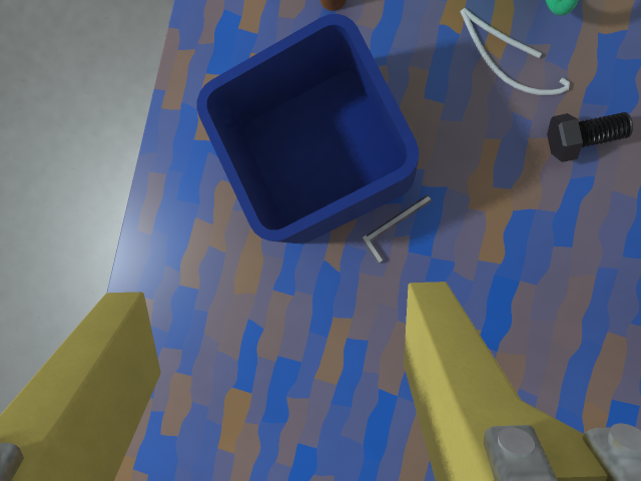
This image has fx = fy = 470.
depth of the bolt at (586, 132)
About 13.7 in
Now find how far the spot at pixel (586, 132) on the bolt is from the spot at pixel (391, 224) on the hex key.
About 6.3 in
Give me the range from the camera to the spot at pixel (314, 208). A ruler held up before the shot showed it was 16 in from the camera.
16 in
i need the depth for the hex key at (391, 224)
About 15.4 in
